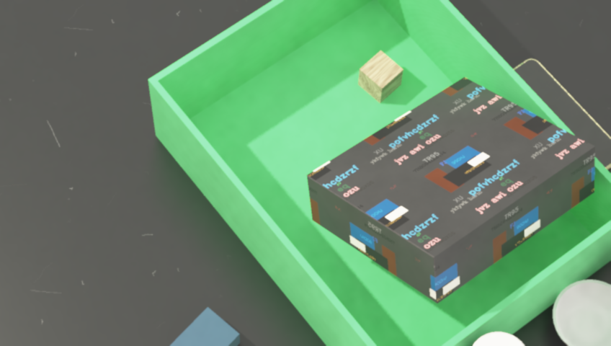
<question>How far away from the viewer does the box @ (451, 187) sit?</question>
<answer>4.9 feet.</answer>
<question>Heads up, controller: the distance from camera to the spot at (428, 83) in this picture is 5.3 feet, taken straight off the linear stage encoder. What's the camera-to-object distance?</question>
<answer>5.3 feet.</answer>
